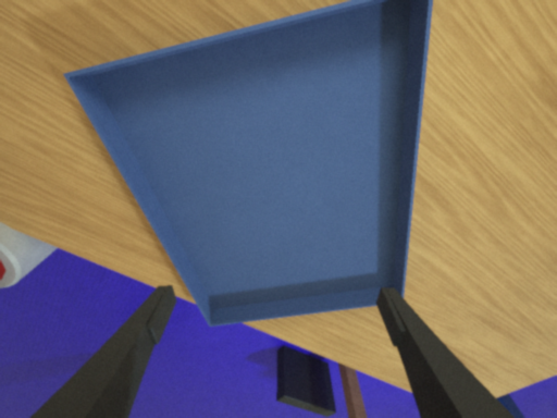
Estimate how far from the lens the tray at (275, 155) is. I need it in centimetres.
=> around 20.4 centimetres
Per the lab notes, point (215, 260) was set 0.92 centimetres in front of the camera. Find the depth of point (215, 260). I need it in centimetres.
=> 0.92 centimetres can't be right. It looks like about 26.6 centimetres.
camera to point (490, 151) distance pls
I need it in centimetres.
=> around 20.6 centimetres
